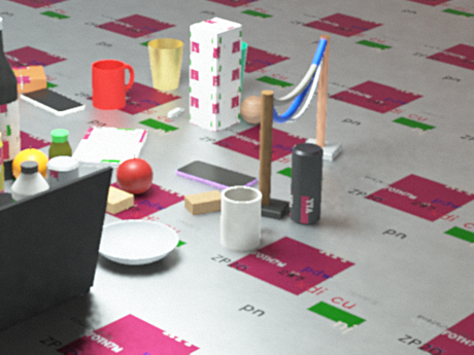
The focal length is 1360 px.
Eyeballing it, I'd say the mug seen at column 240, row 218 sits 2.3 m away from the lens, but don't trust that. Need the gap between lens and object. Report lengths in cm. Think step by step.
True size ~ 10.8 cm
Opposite edges: (240, 250), (241, 186)
Size in pixels = sqrt((241 - 240)**2 + (250 - 186)**2) = 64 px
Distance = focal length * true size / size in pixels = 1360 * 10.8 / 64 = 229.5 cm
